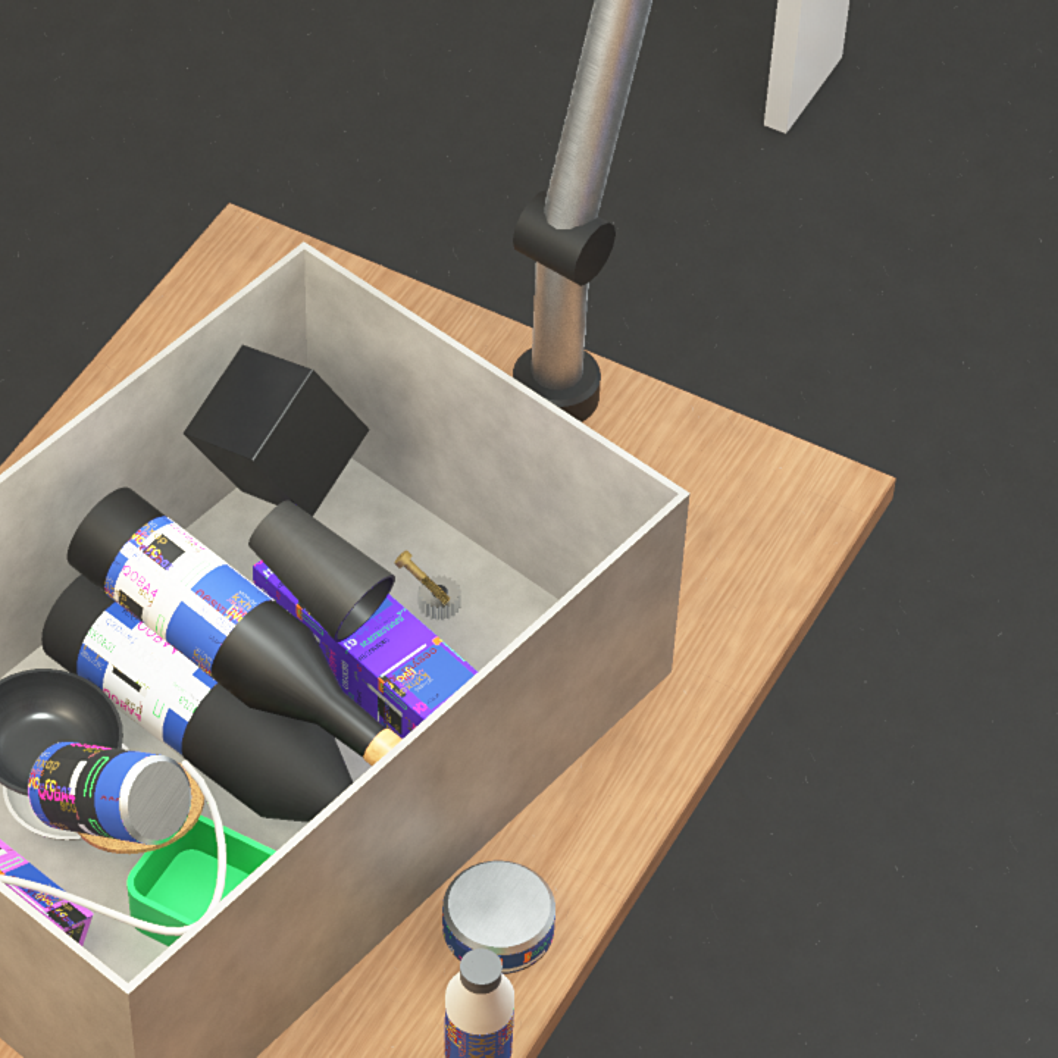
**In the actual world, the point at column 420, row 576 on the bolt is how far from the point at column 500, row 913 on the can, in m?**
0.3 m.

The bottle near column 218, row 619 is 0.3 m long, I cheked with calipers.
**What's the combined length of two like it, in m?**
0.6 m.

